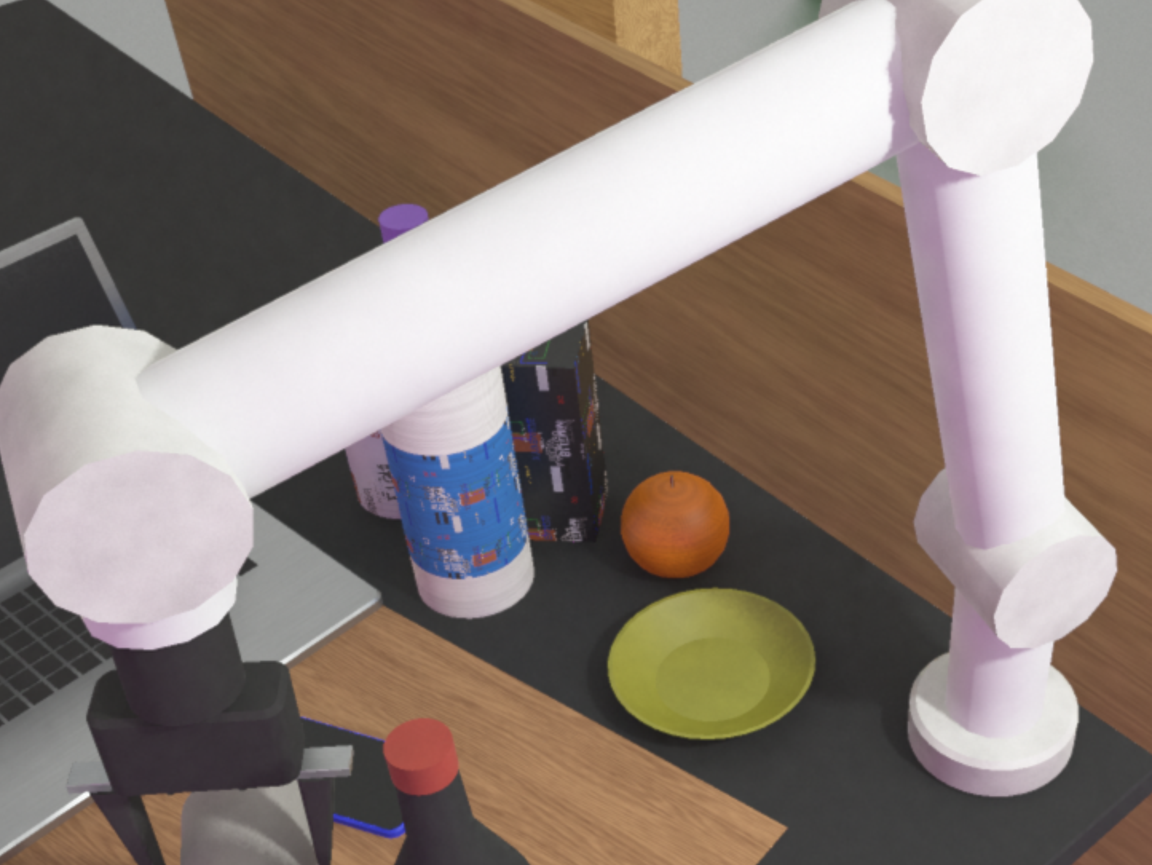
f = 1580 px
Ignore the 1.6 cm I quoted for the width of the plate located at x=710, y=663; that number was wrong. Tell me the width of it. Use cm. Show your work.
Distance from the camera ~ 111.6 cm
Opposite edges: (608, 663), (814, 663)
Size in pixels = 814 - 608 = 206 px
Actual size = distance from the camera * size in pixels / focal length = 111.6 * 206 / 1580 = 14.6 cm
